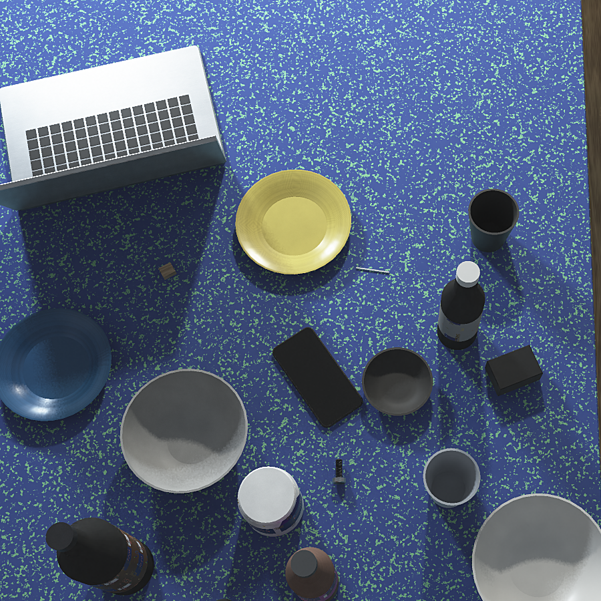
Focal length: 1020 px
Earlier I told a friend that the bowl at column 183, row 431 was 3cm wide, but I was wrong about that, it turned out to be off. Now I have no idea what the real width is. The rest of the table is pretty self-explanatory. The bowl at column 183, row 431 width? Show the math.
Depth ≈ 140.5 cm
Edges: (137, 477), (229, 385)
Span in pixels = sqrt((229 - 137)^2 + (477 - 385)^2) = 130 px
Physical span = depth * span in pixels / focal length = 140.5 * 130 / 1020 = 17.9 cm
